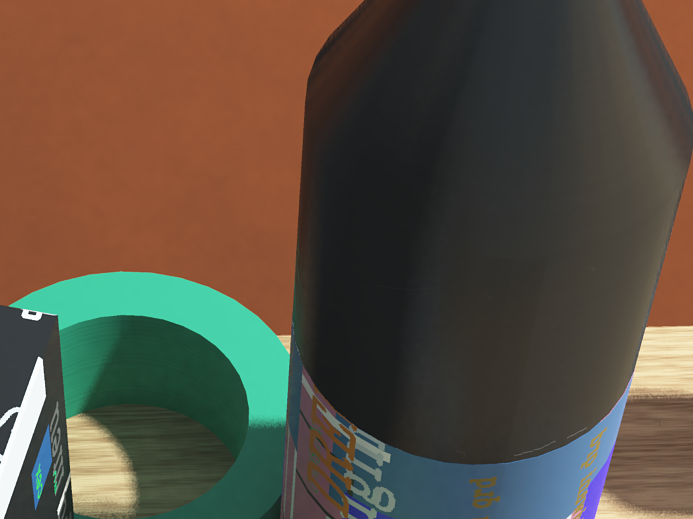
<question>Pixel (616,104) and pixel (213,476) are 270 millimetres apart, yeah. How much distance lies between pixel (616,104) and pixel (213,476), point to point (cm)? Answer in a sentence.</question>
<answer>I get 27 centimetres.</answer>
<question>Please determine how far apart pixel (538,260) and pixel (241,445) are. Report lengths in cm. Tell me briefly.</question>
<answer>23.6 centimetres</answer>
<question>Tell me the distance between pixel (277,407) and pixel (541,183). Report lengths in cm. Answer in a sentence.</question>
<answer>It comes to 21.2 centimetres.</answer>
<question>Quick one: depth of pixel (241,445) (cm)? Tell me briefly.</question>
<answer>64.4 centimetres from the camera.</answer>
